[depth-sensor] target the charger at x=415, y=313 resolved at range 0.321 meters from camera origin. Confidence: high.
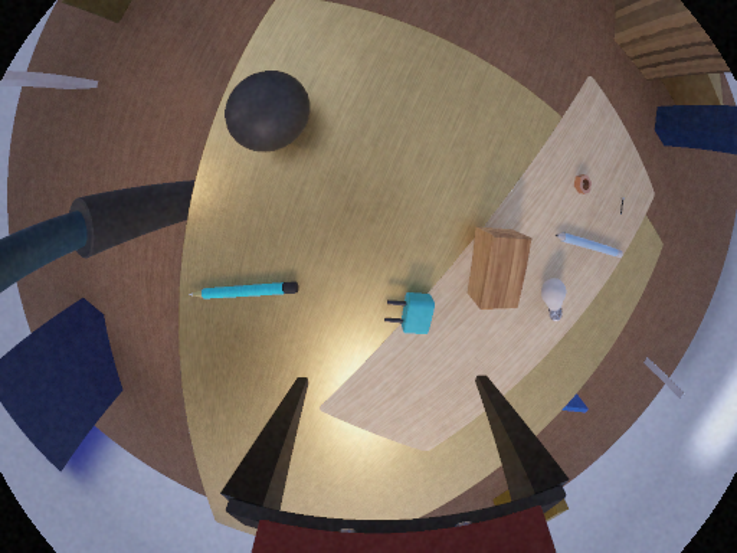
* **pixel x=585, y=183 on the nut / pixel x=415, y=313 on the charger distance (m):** 0.334
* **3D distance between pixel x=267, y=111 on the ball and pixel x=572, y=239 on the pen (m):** 0.424
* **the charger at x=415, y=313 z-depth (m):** 0.321
